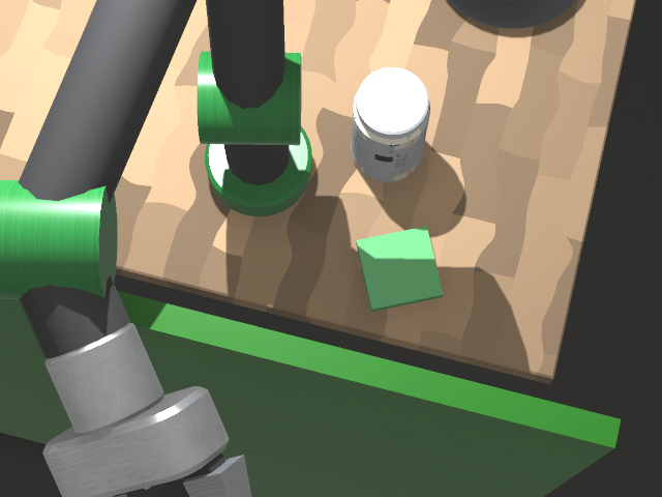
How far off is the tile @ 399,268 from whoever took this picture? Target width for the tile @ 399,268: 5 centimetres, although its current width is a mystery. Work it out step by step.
True size ≈ 6.8 cm
Edges: (364, 276), (434, 261)
Apparent size = sqrt((434 - 364)^2 + (276 - 261)^2) = 72 px
Focal length ≈ 1400 px
Depth = focal length * true size / apparent size = 1400 * 6.8 / 72 = 132.2 cm
